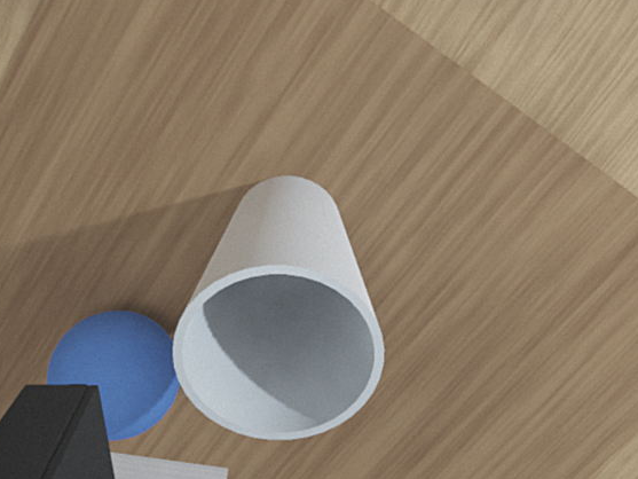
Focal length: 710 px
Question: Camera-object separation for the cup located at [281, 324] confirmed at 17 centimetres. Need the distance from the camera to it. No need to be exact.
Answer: 17 centimetres

